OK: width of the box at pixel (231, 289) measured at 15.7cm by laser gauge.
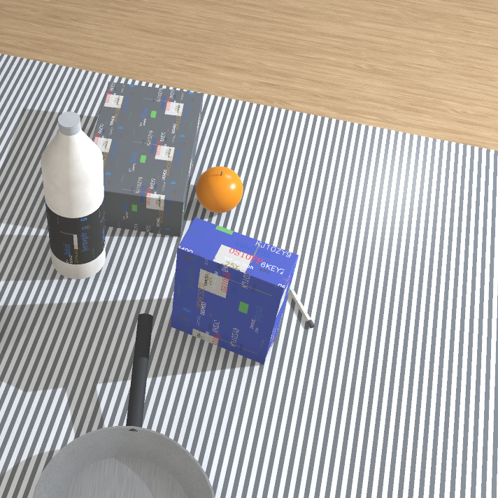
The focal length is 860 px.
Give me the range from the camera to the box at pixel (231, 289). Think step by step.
True size ~ 15.7 cm (as stated)
Edges: (176, 271), (283, 310)
Apparent size = sqrt((283 - 176)**2 + (310 - 271)**2) = 114 px
Distance from the camera = focal length * true size / apparent size = 860 * 15.7 / 114 = 118.4 cm
